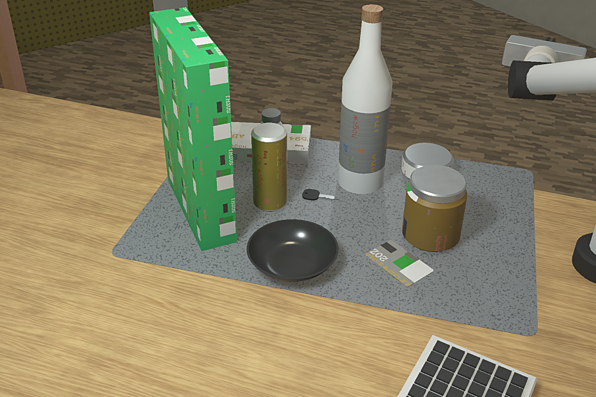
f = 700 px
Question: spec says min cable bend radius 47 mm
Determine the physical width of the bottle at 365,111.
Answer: The bottle at 365,111 measures 75 mm across.

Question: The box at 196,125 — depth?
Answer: Along the camera's viewing axis, the box at 196,125 is 896 mm out.

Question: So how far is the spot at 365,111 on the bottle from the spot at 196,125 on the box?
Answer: Straight-line distance, the spot at 365,111 on the bottle to the spot at 196,125 on the box: 279 mm.

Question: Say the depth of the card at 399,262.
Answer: The distance from the camera to the card at 399,262 is 992 mm.

